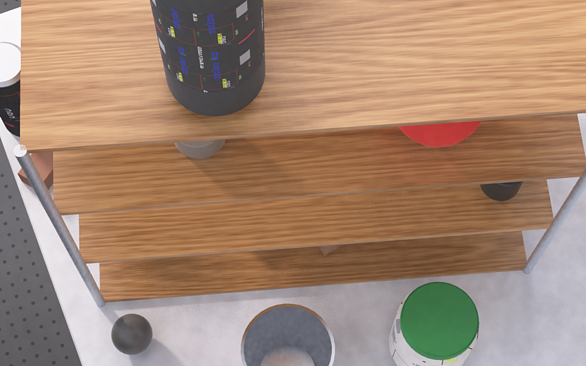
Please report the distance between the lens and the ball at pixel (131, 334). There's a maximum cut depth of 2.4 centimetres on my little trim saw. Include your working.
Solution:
Physical size ≈ 4.1 cm
Opposite edges: (113, 325), (149, 343)
Size in pixels = √((149 − 113)² + (343 − 325)²) = 40 px
Focal length ≈ 1150 px
Distance = focal length × physical size ÷ size in pixels = 1150 × 4.1 ÷ 40 = 117.9 cm
